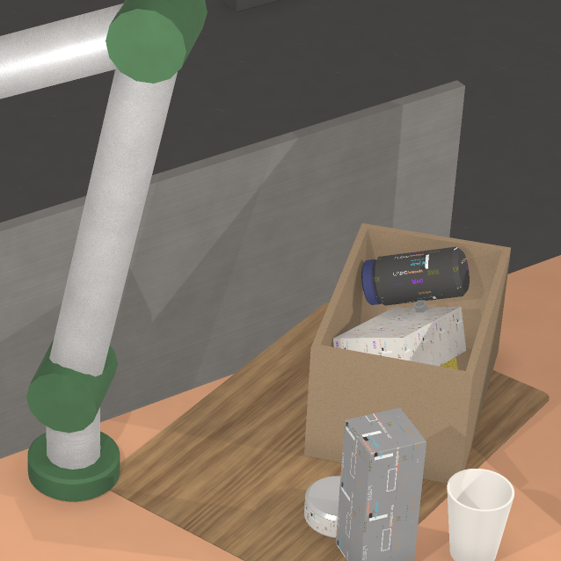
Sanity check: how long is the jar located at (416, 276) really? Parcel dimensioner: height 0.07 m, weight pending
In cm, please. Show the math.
Distance ≈ 276.5 cm
Edge pixels: (363, 283), (468, 270)
Size in the image = √((468 - 363)² + (283 - 270)²) = 106 px
Focal length ≈ 2100 px
Actual size = distance × size in the image / focal length = 276.5 × 106 / 2100 = 14.0 cm
